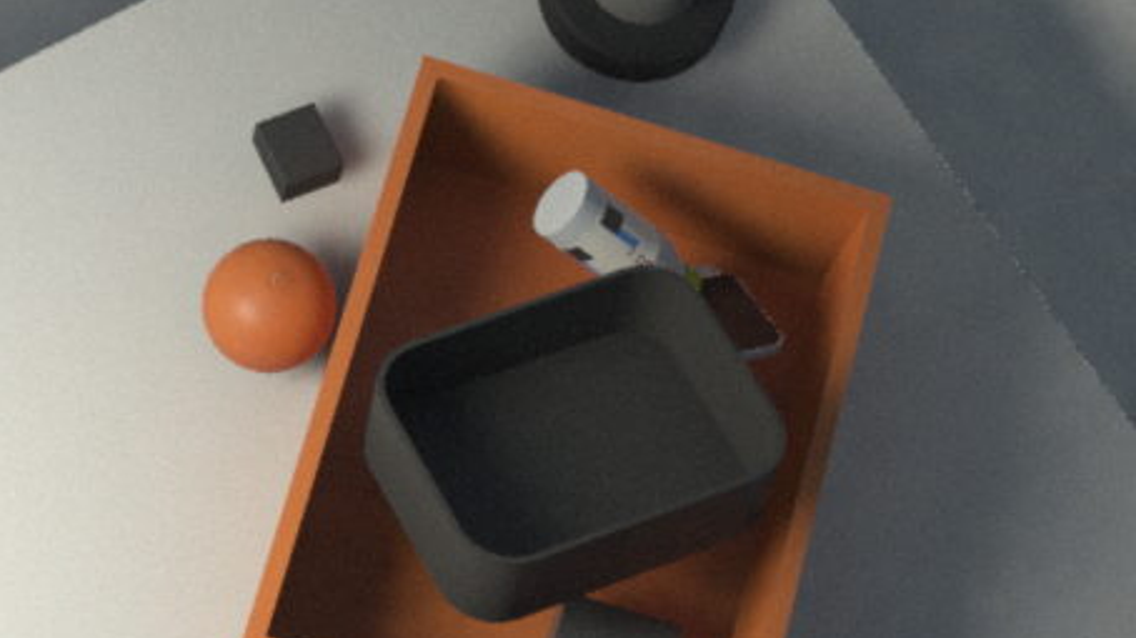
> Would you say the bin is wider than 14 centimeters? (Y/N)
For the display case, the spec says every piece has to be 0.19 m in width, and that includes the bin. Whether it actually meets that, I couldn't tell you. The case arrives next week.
Y
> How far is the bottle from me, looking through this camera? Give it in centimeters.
202 centimeters
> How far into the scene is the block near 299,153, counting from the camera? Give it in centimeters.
213 centimeters
